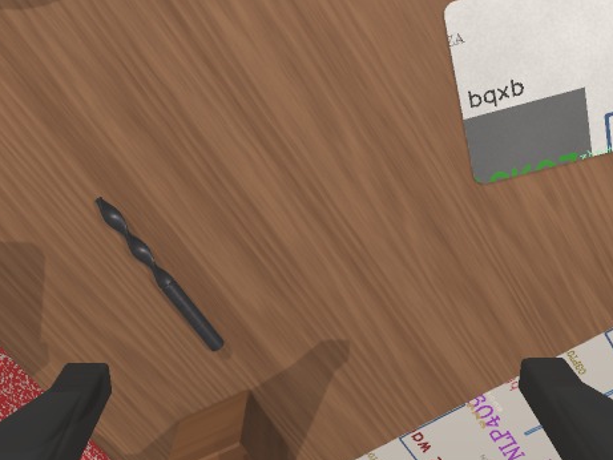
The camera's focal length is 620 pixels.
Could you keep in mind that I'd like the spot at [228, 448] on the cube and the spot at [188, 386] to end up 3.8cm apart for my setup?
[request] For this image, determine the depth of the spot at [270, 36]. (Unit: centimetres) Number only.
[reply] 17.6
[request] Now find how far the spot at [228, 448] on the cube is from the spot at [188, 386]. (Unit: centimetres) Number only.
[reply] 3.4
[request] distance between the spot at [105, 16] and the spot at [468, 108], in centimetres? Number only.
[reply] 10.7
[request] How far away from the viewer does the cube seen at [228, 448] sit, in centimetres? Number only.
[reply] 19.5
